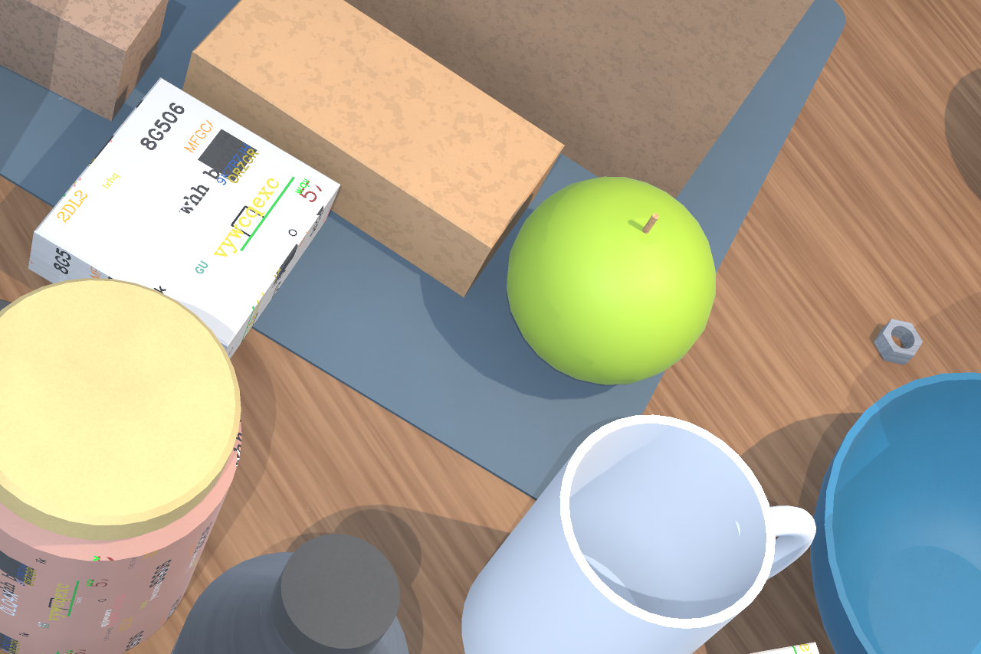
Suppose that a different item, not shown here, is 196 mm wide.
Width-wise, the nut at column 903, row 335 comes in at 17 mm.
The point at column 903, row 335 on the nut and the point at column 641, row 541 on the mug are 186 mm apart.
